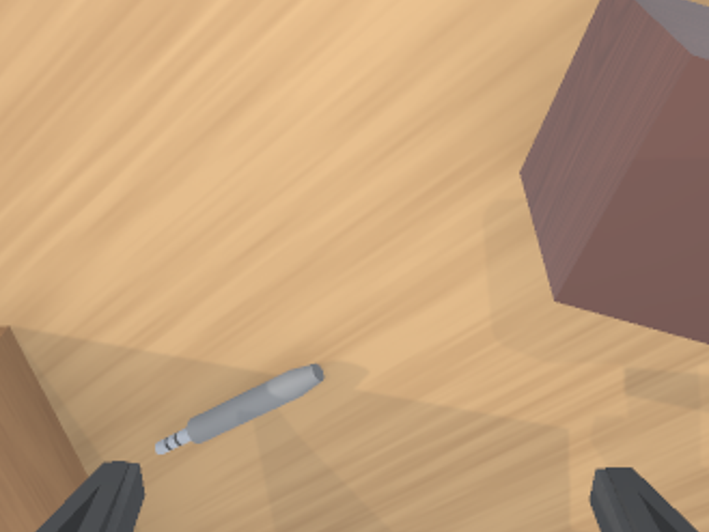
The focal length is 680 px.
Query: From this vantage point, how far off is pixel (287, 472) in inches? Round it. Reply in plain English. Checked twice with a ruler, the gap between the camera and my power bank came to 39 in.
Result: Approximately 8 in.
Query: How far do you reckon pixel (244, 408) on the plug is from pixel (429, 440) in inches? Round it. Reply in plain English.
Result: Straight line: 2 in.
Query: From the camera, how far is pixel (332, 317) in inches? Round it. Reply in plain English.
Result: It's about 6 in away.
